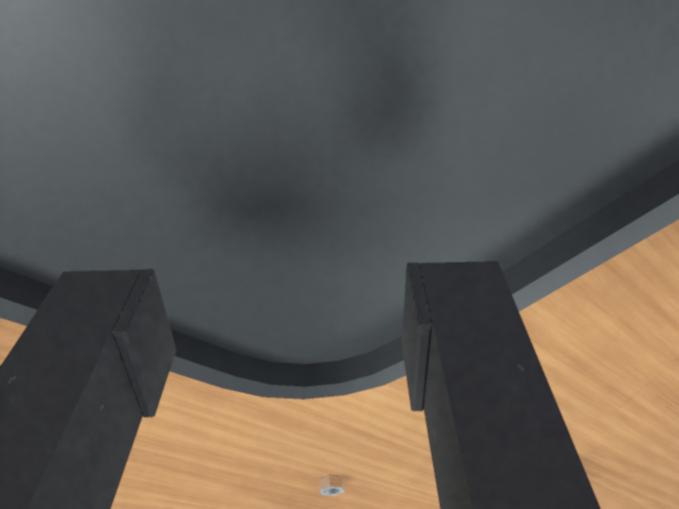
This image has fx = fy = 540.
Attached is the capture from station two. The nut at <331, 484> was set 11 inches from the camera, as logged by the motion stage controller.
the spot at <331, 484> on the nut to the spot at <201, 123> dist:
8.7 inches
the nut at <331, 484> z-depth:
11 inches
